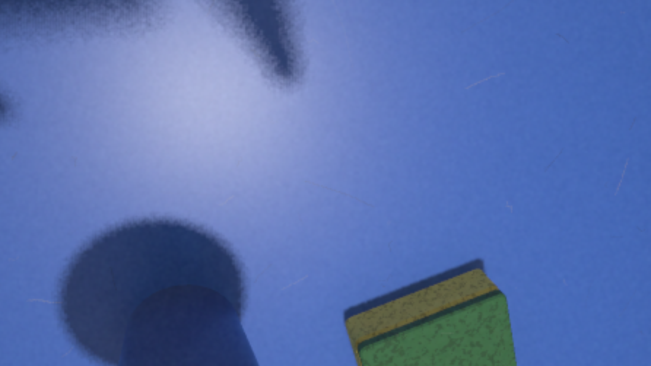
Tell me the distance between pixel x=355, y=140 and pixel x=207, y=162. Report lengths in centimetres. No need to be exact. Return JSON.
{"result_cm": 6}

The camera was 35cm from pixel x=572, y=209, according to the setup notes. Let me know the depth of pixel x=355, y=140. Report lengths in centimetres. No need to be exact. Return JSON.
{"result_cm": 30}

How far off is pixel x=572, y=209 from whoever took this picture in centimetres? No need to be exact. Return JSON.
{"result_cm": 35}

